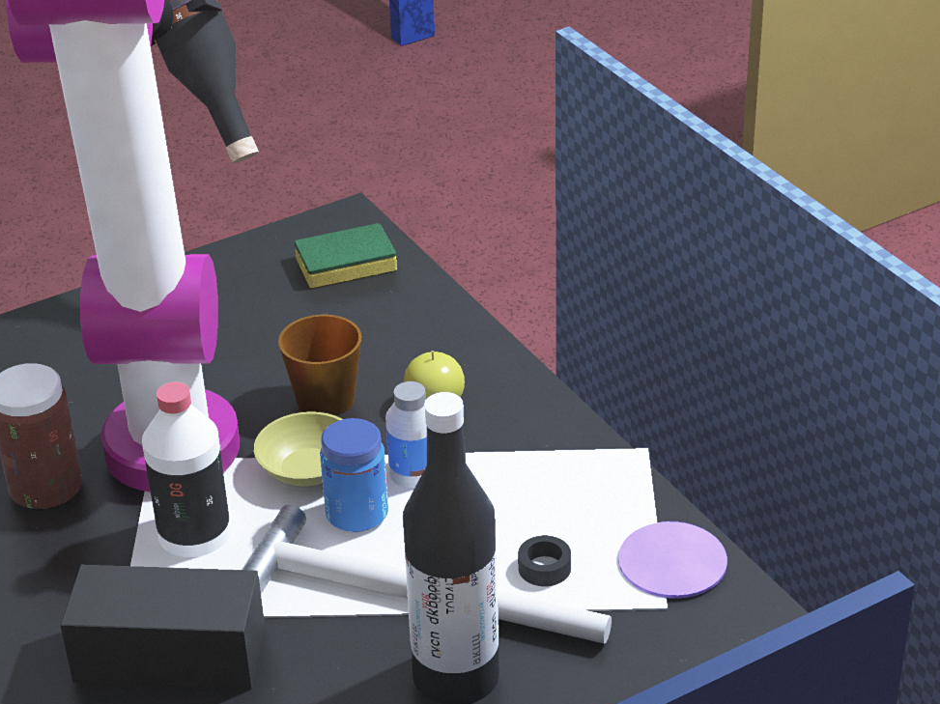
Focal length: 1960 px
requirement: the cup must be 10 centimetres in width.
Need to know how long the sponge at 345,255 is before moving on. 11 centimetres or so.
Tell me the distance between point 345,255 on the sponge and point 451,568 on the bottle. My estimate is 69 centimetres.
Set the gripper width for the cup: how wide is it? I'd say 7 centimetres.
